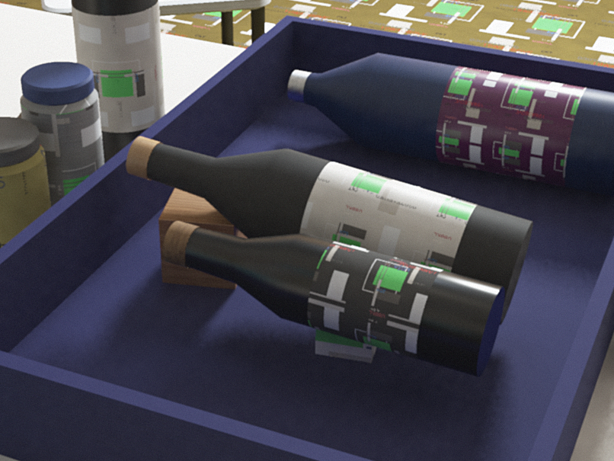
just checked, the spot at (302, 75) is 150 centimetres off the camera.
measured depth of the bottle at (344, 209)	111 centimetres
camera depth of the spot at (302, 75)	150 centimetres
